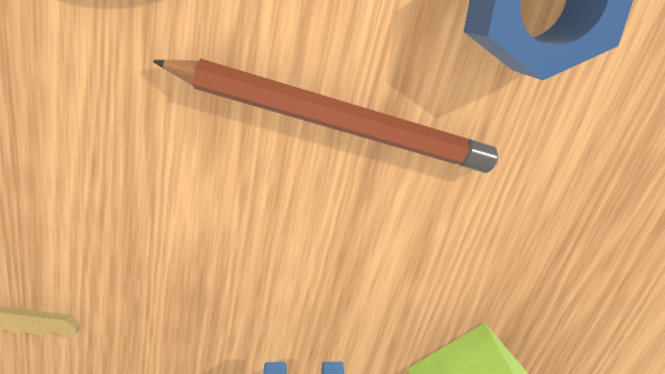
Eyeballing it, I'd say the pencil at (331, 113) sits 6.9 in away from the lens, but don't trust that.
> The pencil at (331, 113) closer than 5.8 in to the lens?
yes
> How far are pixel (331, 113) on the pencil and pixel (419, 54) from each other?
roughly 1.2 in
